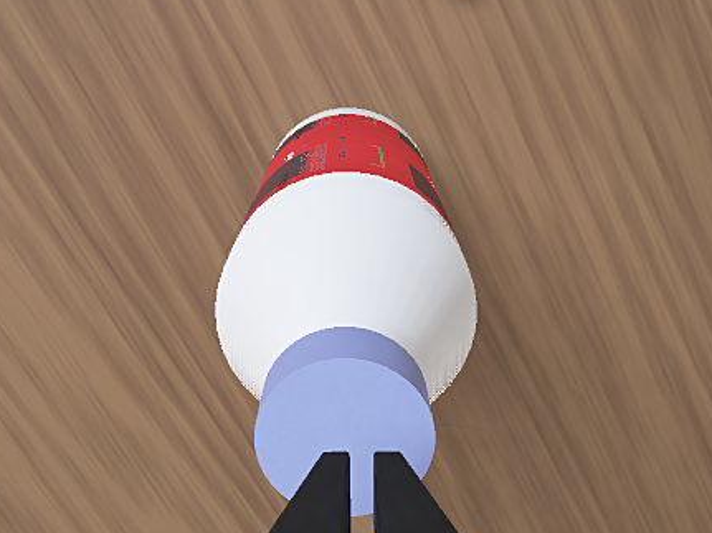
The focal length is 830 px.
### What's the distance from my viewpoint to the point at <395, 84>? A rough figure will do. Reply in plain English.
29 cm.

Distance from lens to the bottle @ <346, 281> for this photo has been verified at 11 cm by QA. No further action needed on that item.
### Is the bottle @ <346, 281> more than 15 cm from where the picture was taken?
no

